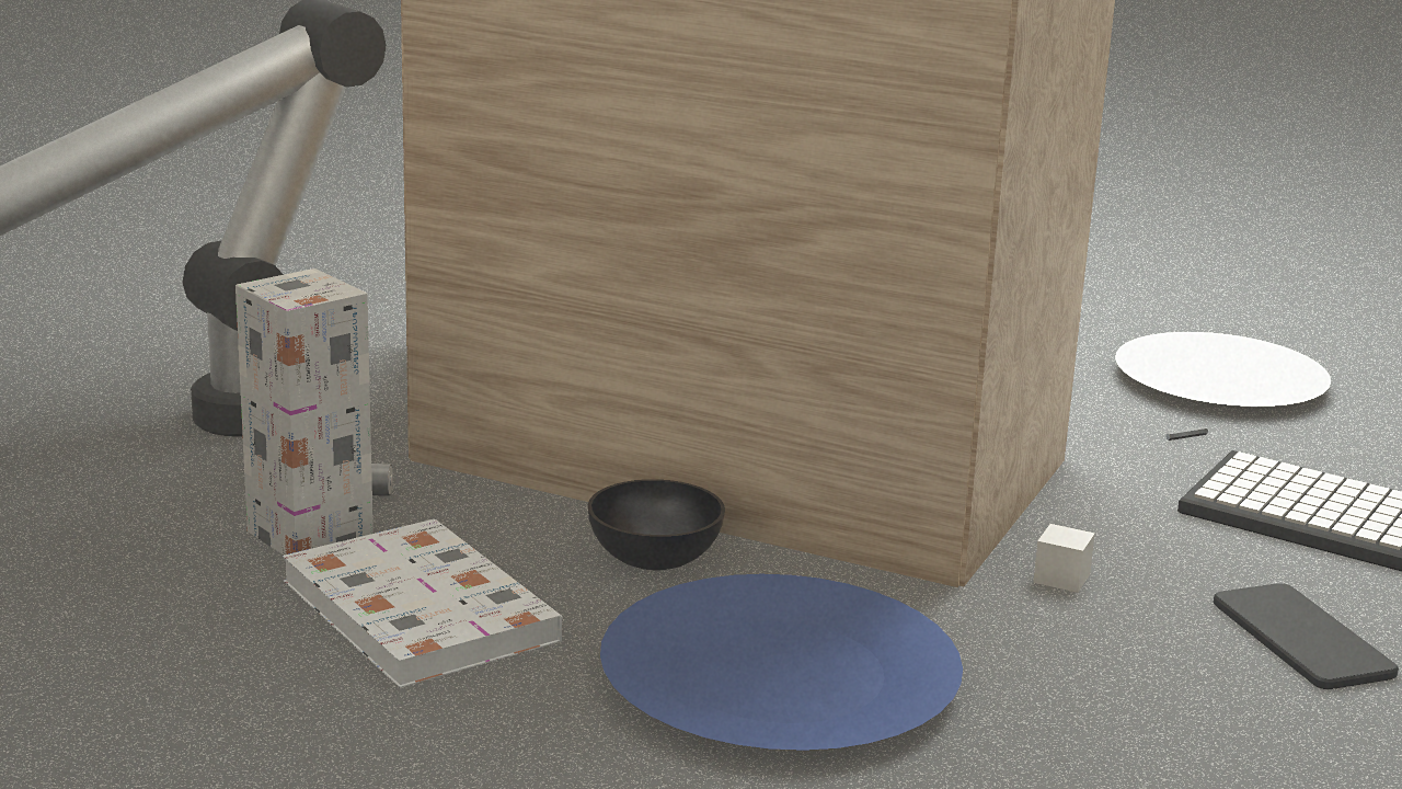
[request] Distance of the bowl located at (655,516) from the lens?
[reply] ~1.61 meters
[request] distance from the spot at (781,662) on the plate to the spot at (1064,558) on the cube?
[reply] ~0.26 meters
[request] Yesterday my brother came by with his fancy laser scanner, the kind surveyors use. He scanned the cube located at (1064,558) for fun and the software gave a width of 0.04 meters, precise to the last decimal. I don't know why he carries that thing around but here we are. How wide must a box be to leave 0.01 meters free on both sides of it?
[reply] 0.06 meters
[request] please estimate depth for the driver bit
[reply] ~1.82 meters
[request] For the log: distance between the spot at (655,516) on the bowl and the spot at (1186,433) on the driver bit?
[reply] ~0.52 meters
